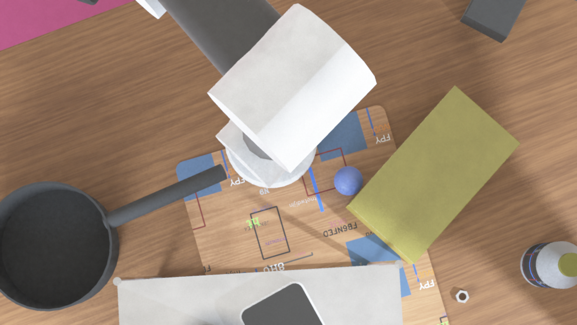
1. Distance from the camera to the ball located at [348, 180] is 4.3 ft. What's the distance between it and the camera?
4.3 ft
